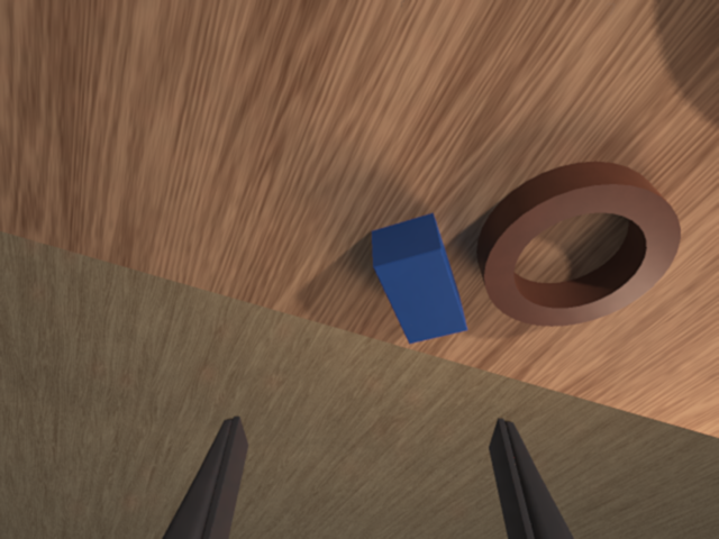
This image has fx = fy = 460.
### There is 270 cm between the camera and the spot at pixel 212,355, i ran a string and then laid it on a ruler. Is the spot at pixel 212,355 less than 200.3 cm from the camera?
No.

